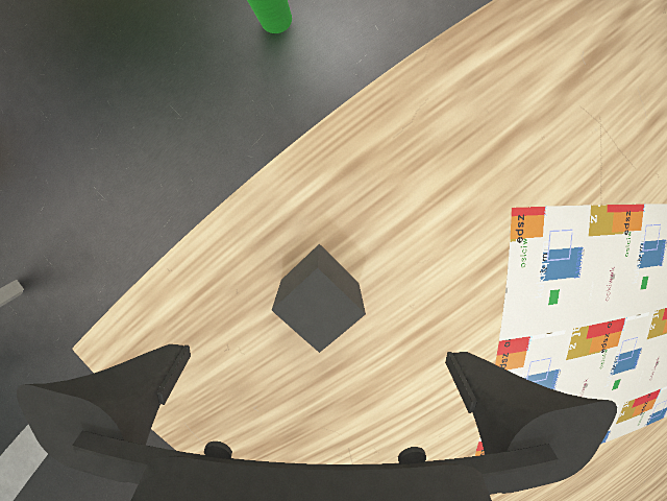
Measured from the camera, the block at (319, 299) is 15.4 centimetres away.
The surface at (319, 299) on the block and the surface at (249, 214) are 5.8 centimetres apart.
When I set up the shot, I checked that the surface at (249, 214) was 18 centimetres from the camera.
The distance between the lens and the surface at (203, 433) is 22.1 centimetres.
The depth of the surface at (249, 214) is 18 centimetres.
